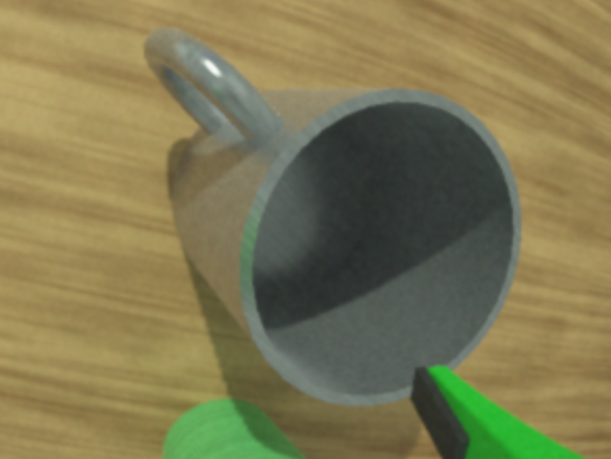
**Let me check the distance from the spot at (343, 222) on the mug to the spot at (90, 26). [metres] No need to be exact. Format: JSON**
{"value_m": 0.12}

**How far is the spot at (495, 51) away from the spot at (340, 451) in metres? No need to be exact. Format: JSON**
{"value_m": 0.19}

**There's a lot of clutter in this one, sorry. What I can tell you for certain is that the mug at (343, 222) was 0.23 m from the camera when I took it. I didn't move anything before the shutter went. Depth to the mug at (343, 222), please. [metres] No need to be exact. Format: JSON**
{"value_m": 0.23}

